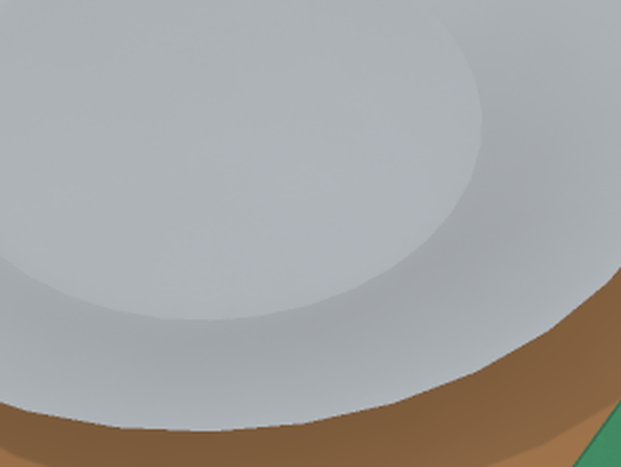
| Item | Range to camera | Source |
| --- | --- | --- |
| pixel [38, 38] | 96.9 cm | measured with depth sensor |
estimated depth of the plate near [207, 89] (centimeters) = 95.6
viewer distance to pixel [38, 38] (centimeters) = 96.9
